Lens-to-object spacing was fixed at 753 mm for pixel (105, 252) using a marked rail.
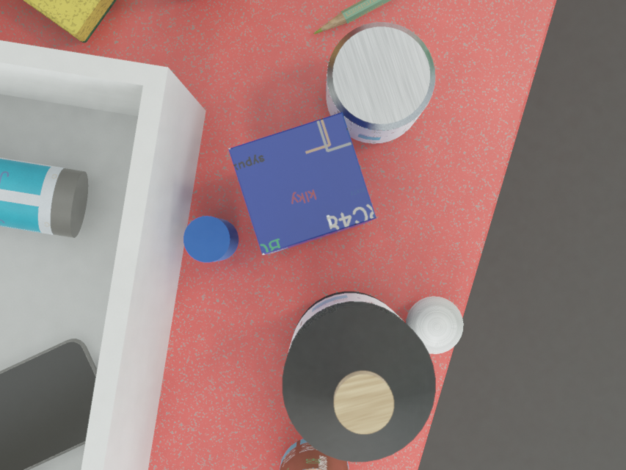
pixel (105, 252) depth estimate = 753 mm
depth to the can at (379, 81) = 662 mm
